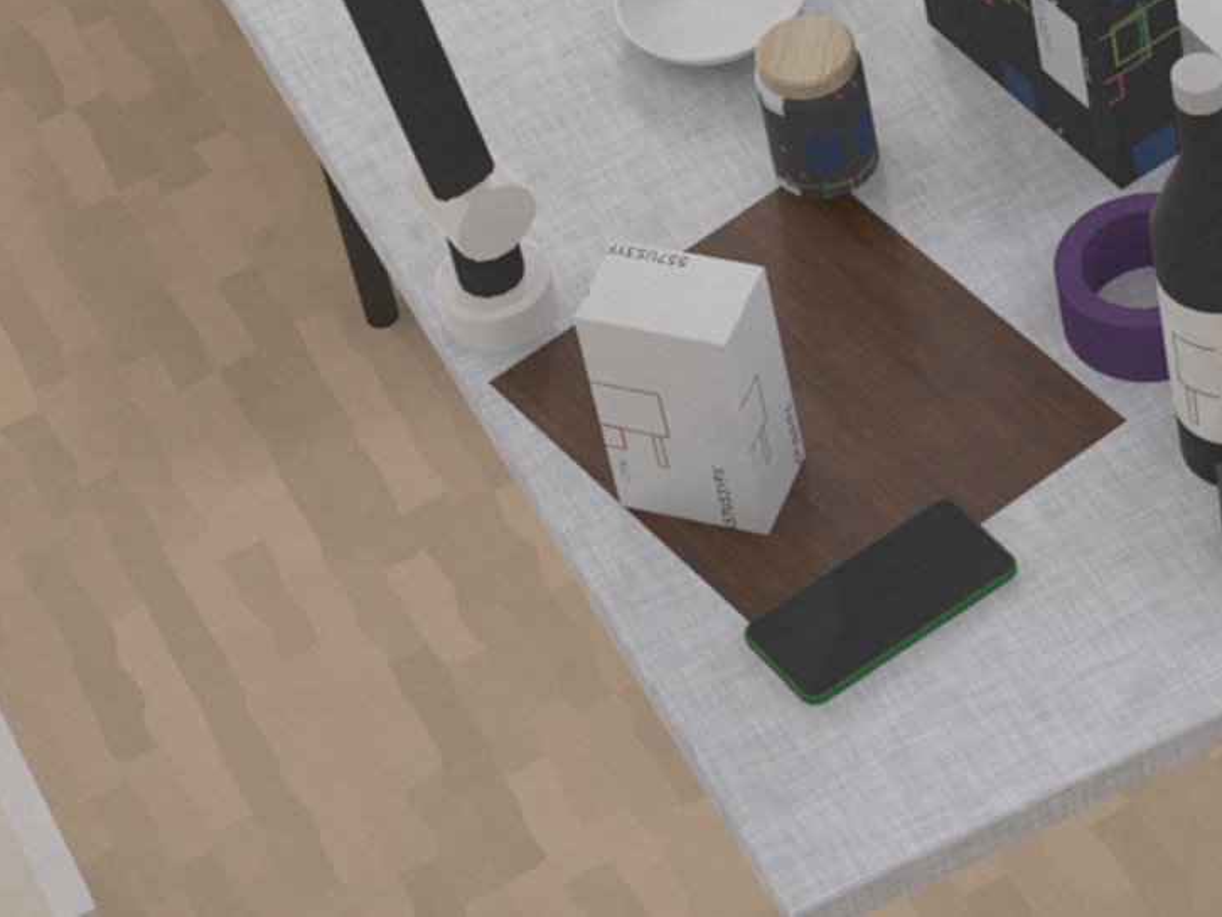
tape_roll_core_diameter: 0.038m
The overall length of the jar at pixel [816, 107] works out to 0.1m.
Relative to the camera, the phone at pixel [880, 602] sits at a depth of 3.1m.
